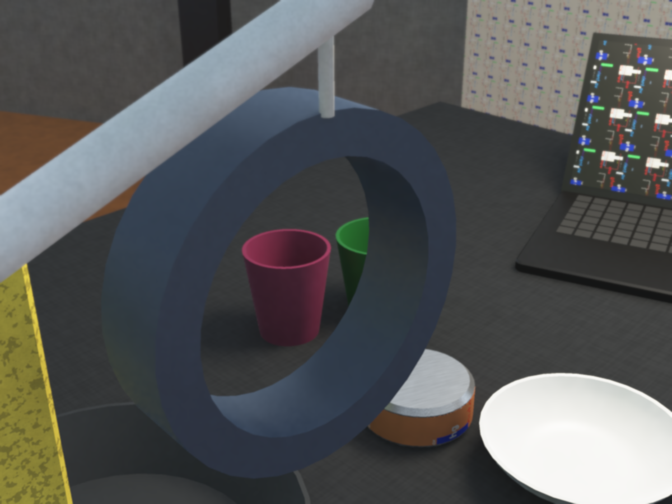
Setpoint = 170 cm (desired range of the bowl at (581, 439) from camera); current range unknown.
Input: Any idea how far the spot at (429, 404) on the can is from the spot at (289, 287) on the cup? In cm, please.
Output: ~16.3 centimetres
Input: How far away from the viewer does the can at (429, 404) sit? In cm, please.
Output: ~60.4 centimetres
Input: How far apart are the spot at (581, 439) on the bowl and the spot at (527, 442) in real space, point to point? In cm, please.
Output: ~4 centimetres
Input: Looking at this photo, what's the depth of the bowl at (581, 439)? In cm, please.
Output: ~61.6 centimetres
